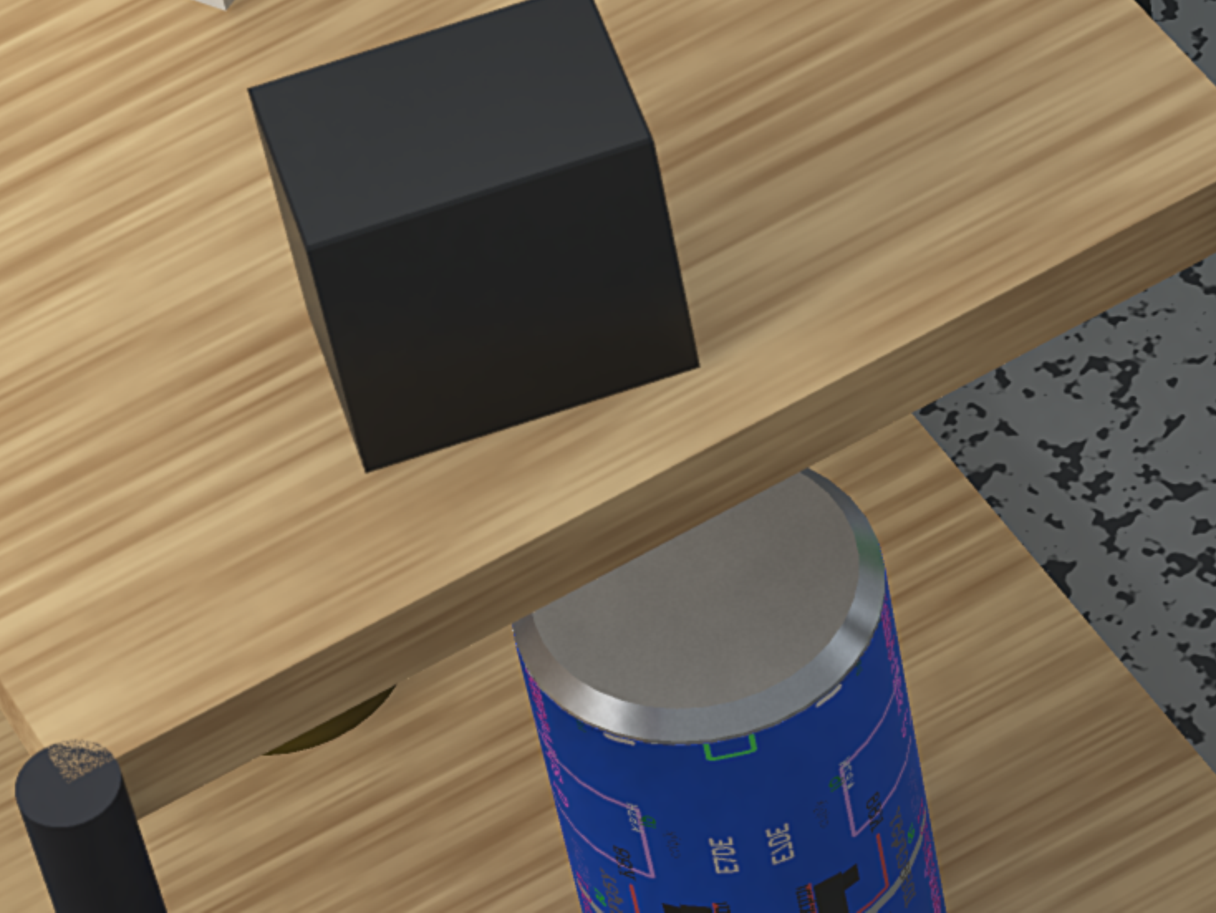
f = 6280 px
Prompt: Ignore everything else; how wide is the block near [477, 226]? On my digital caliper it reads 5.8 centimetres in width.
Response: 5.8 centimetres, as you mentioned.

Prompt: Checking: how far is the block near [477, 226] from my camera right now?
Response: 96.3 centimetres from the camera.

